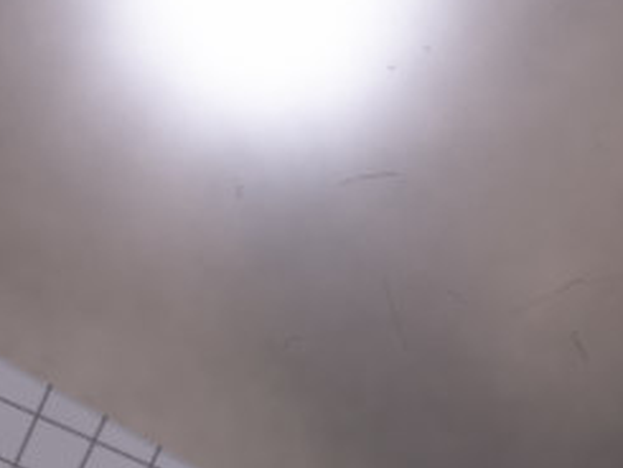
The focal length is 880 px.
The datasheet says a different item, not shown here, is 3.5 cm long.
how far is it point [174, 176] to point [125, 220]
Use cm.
~2.1 cm

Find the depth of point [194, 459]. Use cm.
~30.3 cm

